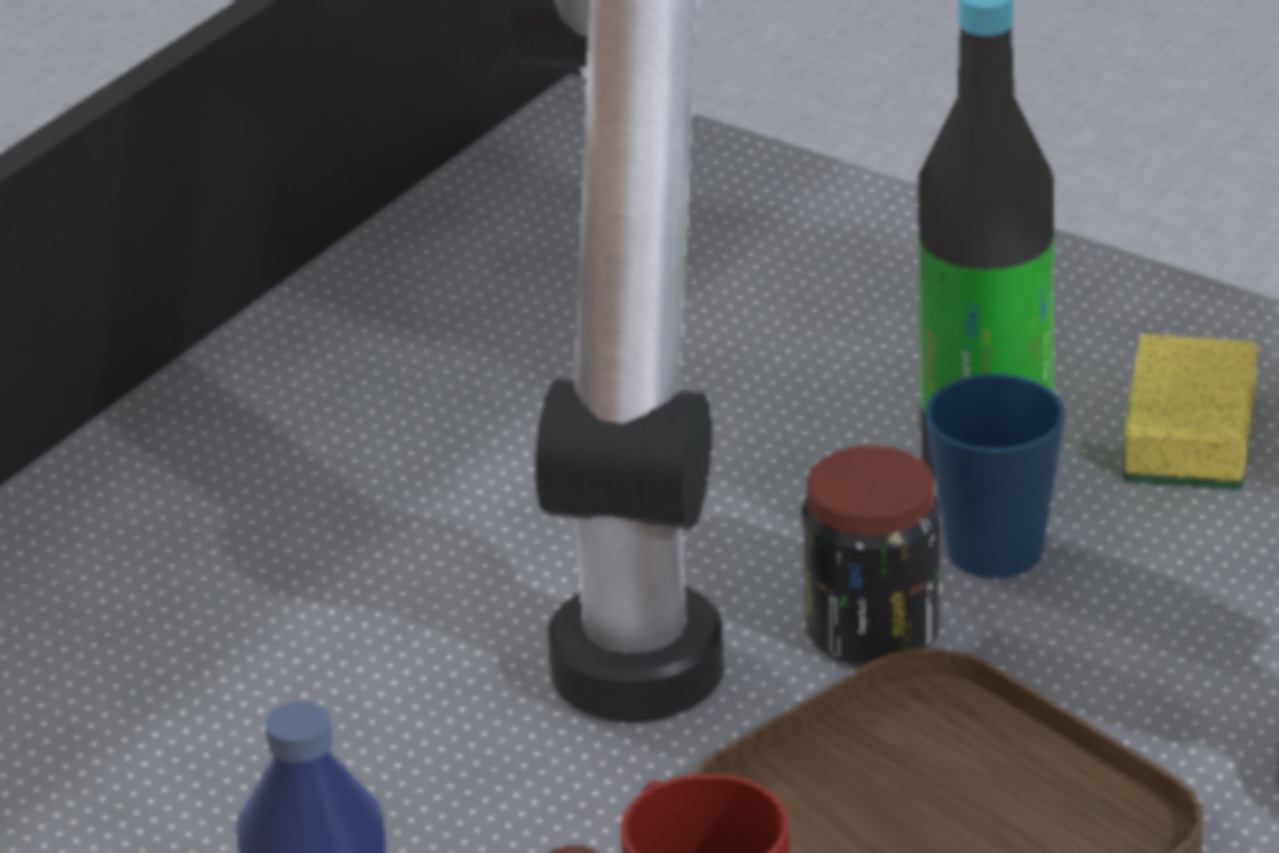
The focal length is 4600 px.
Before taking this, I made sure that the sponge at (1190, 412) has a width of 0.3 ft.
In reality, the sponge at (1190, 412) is 0.3 ft wide.
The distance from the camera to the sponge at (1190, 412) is 11.2 ft.
